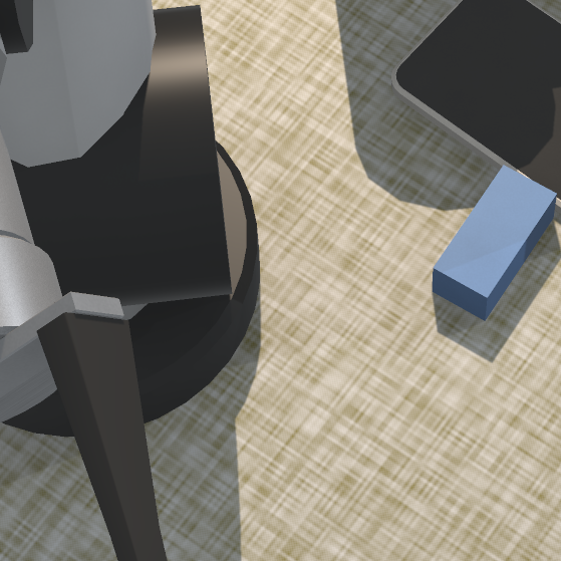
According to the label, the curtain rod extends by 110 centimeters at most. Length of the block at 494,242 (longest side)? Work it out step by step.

Distance ≈ 96.5 cm
Edge pixels: (453, 302), (533, 182)
Apparent span = √((533 - 453)² + (302 - 182)²) = 144 px
Focal length ≈ 2400 px
Real span = distance · apparent span / focal length = 96.5 · 144 / 2400 = 5.8 cm
